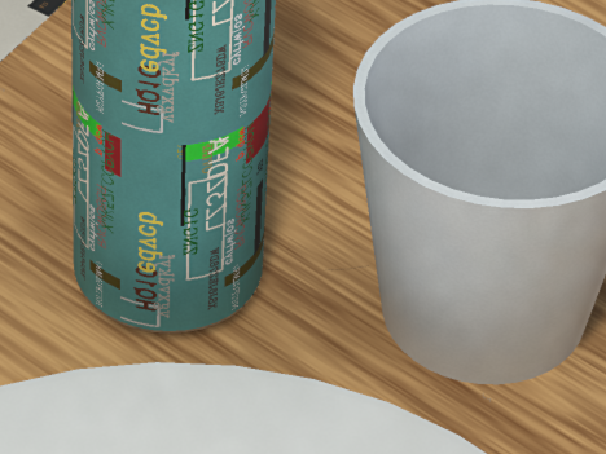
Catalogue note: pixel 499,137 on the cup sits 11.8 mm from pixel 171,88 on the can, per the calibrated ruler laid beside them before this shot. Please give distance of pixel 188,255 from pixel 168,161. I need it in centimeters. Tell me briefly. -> Around 3.6 centimetres, point to point.
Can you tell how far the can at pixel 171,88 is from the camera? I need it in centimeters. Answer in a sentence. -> The depth is 89.1 centimetres.
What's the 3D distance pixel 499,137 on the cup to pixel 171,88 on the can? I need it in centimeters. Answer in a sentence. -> About 11.8 centimetres, going by the photo. Is 11.8 mm a typo?
